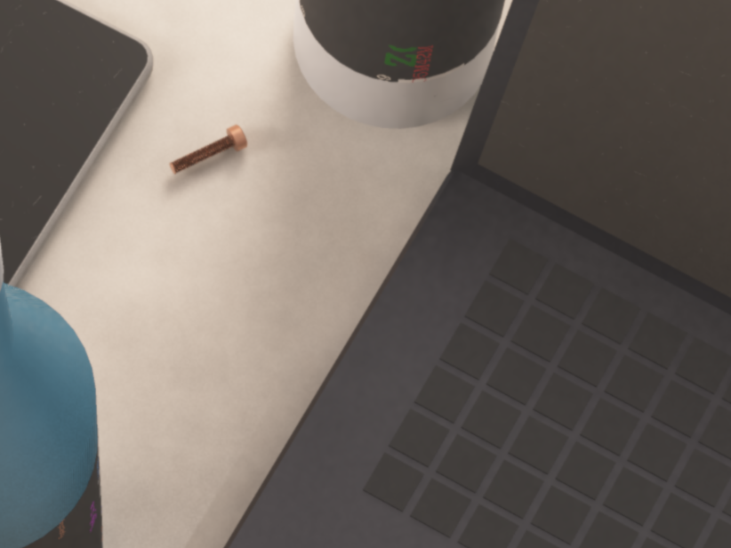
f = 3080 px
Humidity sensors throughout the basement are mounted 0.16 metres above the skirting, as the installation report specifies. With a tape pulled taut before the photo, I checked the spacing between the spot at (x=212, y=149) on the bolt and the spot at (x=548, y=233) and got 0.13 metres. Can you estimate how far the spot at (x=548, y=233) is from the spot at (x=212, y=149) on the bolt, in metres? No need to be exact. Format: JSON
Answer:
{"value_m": 0.13}
